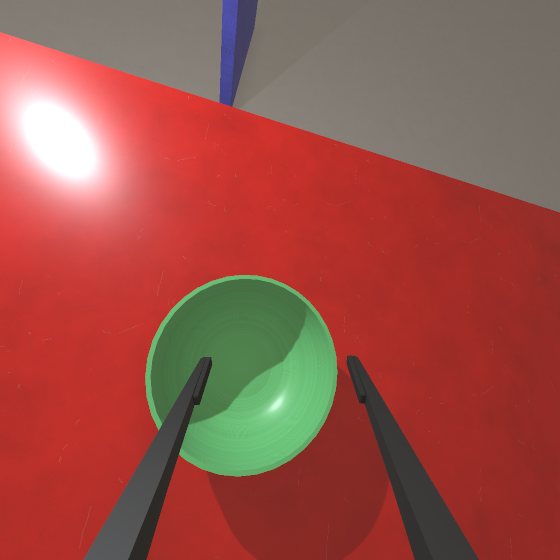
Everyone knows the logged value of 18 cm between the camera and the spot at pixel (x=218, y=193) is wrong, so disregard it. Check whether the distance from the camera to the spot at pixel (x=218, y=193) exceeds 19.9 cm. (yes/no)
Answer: Yes
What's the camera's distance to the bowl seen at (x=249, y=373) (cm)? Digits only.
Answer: 22.7
